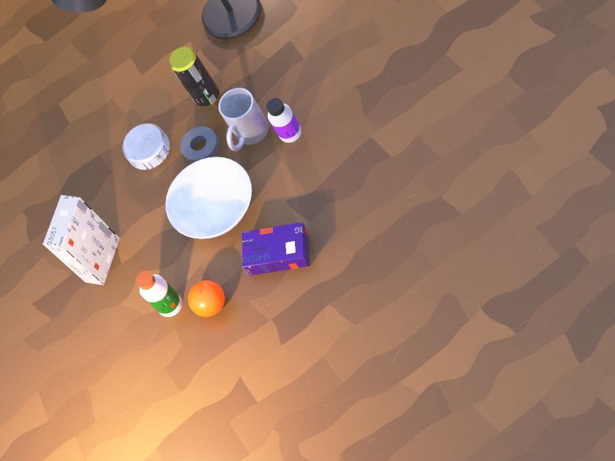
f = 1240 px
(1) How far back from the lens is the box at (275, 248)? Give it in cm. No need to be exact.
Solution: 214 centimetres
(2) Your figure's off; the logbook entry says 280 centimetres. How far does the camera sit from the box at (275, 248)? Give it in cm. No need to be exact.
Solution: 280 centimetres
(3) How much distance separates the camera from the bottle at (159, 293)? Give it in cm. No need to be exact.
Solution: 276 centimetres
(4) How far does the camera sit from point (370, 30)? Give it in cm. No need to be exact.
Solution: 305 centimetres
